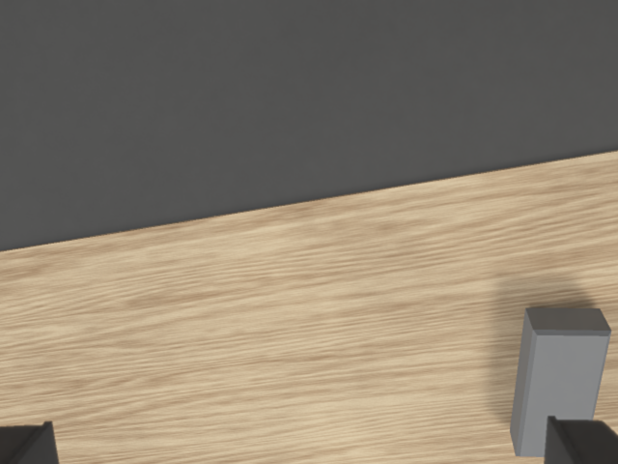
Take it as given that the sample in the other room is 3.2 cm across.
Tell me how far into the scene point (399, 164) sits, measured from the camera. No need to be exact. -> 22 cm
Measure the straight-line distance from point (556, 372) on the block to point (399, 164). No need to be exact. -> 10 cm
